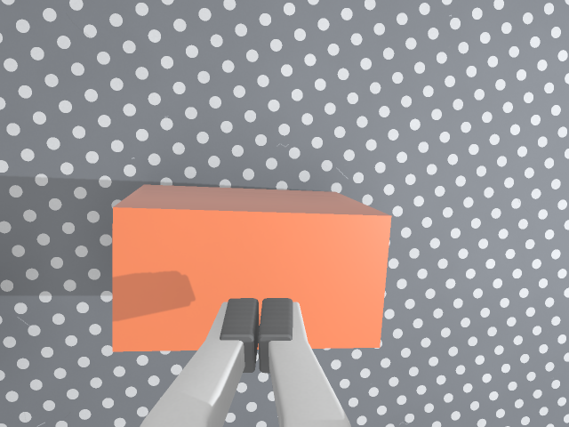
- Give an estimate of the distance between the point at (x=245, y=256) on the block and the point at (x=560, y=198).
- Roughly 19.5 centimeters.
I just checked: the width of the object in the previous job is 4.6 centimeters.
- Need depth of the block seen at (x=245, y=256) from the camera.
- The depth is 16.3 centimeters.
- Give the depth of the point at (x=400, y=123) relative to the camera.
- I'd say 24.3 centimeters.
